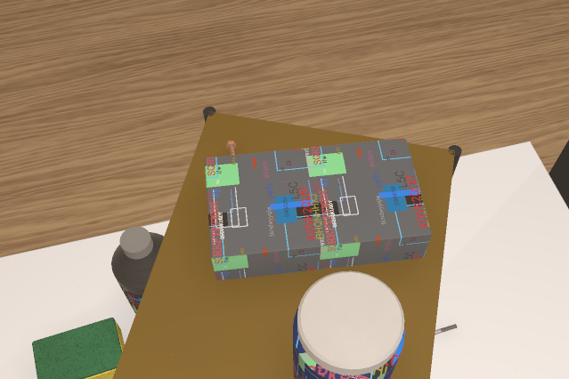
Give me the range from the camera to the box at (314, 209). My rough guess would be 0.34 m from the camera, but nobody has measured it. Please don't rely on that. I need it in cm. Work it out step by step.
Real size ~ 10.3 cm
Endpoints: (311, 147), (323, 268)
Size in pixels = sqrt((323 - 311)**2 + (268 - 147)**2) = 122 px
Focal length ~ 620 px
Distance = focal length * real size / size in pixels = 620 * 10.3 / 122 = 52.3 cm
